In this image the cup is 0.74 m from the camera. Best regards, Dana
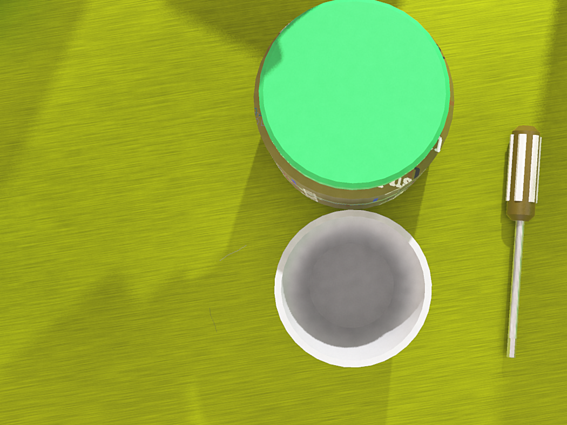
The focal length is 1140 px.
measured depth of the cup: 0.74 m.
